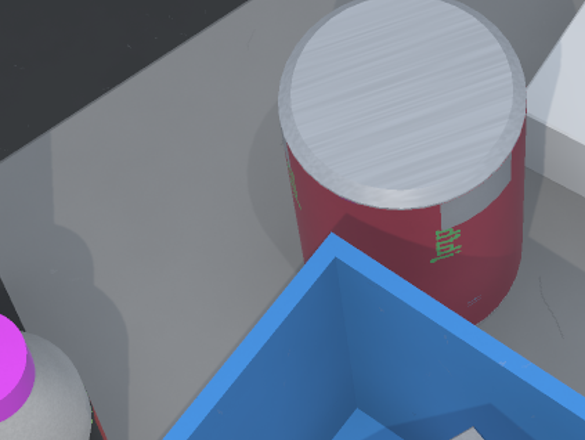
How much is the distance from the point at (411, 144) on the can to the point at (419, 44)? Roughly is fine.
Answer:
3 centimeters.
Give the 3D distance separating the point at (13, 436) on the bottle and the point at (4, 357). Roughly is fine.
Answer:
3 centimeters.
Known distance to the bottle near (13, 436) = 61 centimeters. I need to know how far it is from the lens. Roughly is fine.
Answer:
61 centimeters.
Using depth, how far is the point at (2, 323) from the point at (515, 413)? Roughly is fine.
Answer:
14 centimeters.
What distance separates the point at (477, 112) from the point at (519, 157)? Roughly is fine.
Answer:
2 centimeters.
